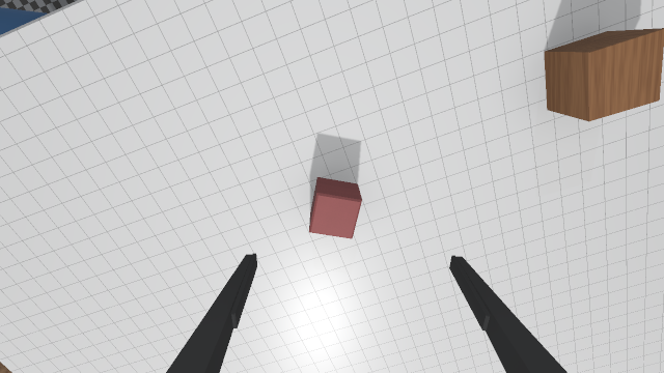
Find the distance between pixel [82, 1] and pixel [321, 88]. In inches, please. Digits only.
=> 6.2
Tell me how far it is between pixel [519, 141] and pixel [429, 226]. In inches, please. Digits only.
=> 3.7
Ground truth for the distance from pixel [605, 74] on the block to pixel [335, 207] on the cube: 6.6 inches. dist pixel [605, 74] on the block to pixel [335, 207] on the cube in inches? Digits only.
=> 6.6
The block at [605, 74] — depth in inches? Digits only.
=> 7
